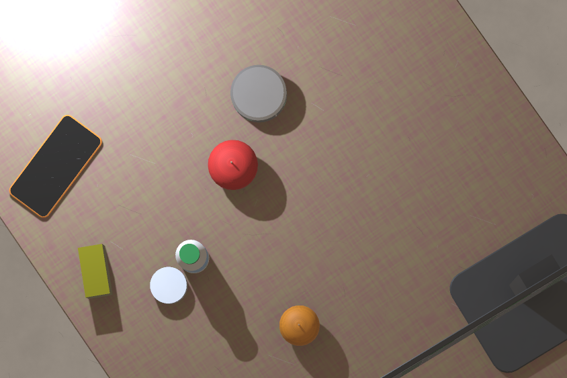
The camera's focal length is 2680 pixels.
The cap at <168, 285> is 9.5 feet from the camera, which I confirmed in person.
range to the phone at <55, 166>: 9.6 feet.
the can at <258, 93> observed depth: 9.5 feet.
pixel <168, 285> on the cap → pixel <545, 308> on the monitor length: 1.3 feet.
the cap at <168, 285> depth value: 9.5 feet.
